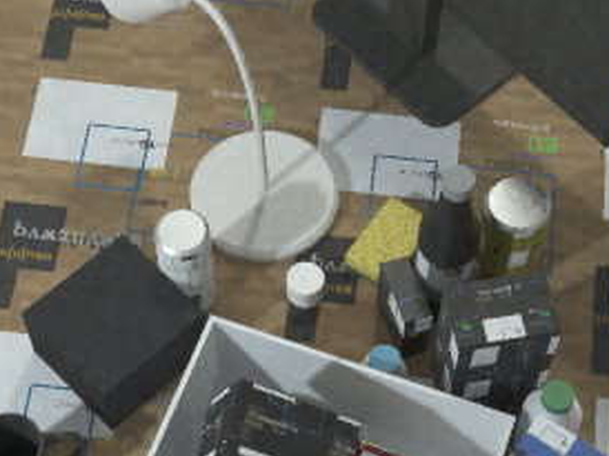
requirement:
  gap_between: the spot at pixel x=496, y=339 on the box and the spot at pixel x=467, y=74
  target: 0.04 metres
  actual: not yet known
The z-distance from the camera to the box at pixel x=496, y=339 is 1.44 metres.
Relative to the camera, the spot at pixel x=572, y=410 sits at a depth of 1.47 metres.
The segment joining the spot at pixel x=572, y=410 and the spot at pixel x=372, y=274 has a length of 0.28 metres.
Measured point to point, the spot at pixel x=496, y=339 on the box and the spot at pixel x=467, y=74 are 0.44 metres apart.
